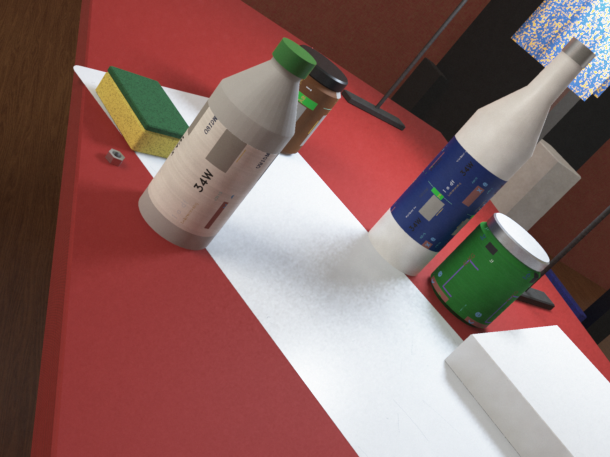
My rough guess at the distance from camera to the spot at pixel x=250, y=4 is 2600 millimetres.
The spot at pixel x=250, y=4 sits 3544 millimetres from the camera.
